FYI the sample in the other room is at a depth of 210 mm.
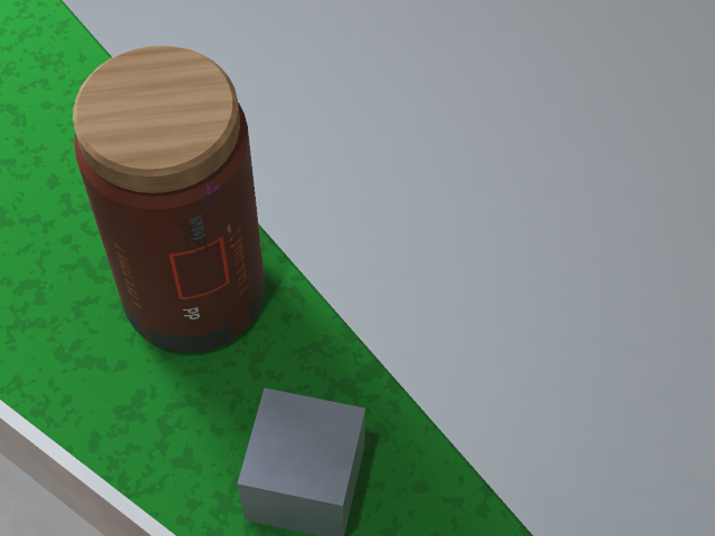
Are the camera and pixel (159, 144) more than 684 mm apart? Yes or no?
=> No
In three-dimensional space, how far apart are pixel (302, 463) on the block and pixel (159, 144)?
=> About 146 mm
